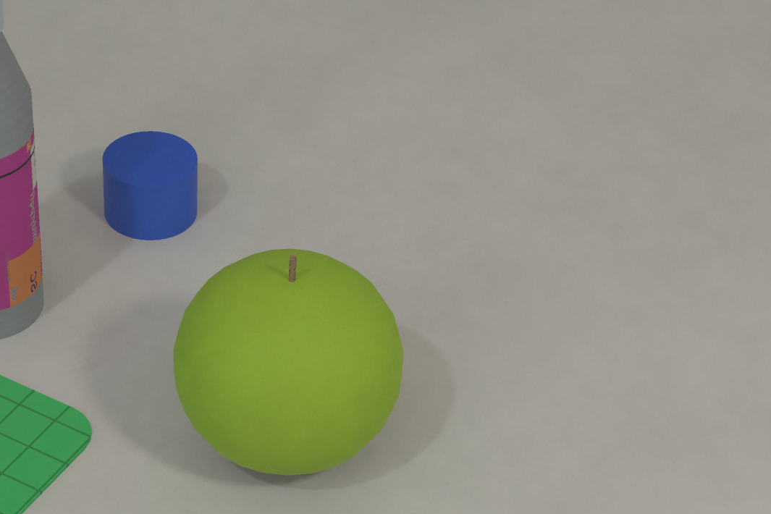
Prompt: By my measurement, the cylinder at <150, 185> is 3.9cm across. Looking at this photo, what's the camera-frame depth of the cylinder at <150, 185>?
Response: 81.8cm

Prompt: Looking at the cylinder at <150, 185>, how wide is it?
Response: 3.9cm

